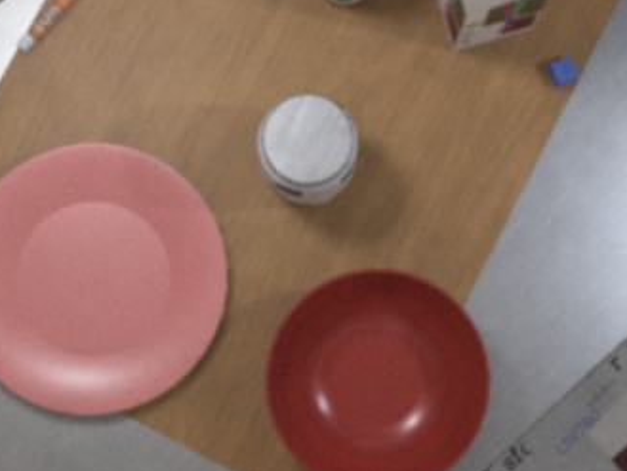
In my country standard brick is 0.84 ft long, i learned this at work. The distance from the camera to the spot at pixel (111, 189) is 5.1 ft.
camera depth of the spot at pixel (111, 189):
5.1 ft.
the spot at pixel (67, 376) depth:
5 ft.
